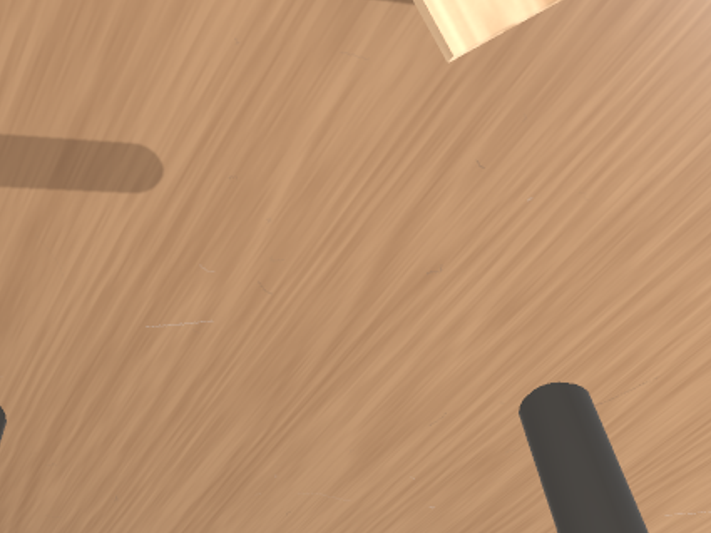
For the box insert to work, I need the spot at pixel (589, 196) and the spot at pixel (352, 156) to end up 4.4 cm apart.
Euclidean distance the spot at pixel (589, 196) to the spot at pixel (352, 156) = 5.1 cm
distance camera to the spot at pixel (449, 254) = 17.7 cm
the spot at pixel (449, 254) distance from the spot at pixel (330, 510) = 10.1 cm
